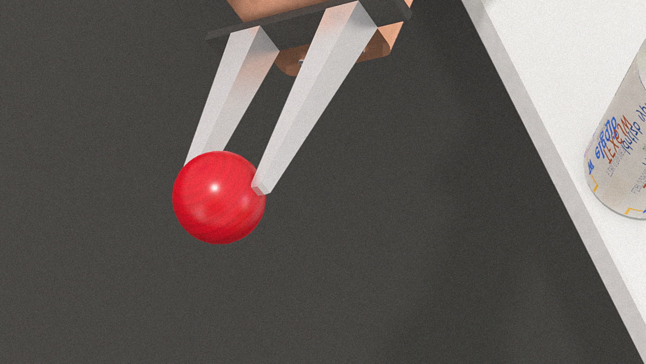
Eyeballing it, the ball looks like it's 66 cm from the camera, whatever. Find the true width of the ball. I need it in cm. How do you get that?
Depth ≈ 62.7 cm
Opposite edges: (174, 213), (250, 186)
Size in the image = √((250 - 174)² + (213 - 186)²) = 81 px
Focal length ≈ 1500 px
Physical size = depth × size in the image / focal length = 62.7 × 81 / 1500 = 3.4 cm
